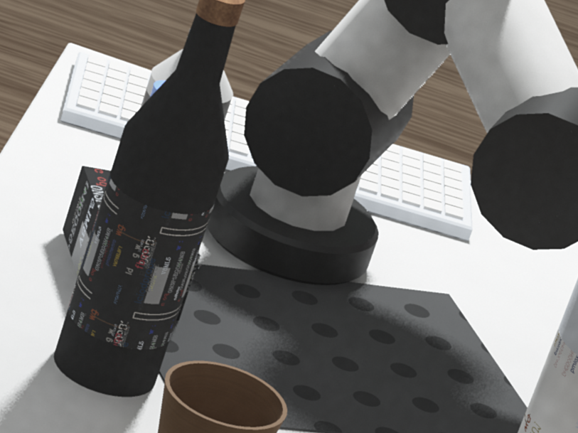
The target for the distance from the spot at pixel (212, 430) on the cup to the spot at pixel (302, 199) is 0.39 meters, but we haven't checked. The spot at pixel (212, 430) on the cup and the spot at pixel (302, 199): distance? 0.44 meters.
